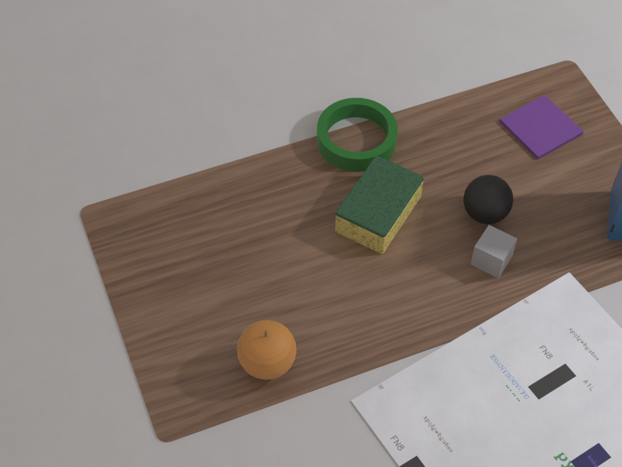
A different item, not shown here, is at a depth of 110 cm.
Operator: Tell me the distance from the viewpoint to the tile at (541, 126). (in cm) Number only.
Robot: 136
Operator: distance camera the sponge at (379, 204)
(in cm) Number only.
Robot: 124.9
